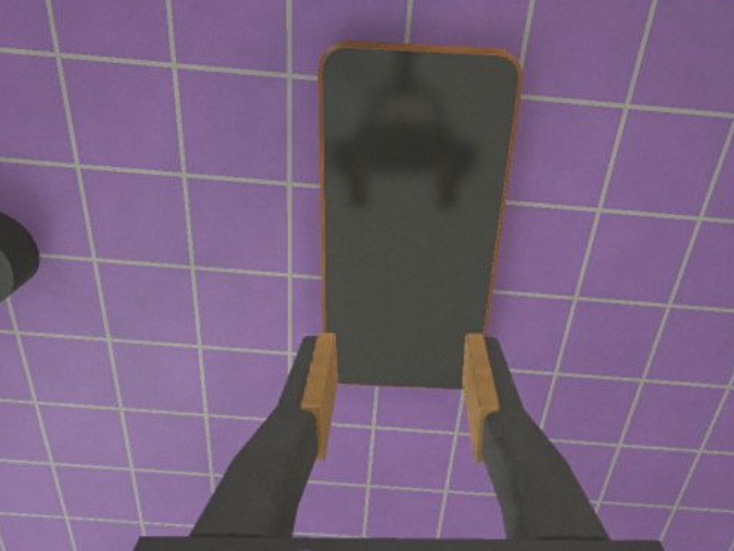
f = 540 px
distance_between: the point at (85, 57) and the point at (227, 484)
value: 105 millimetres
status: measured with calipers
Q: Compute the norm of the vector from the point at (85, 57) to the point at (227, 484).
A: Straight line: 105 millimetres.
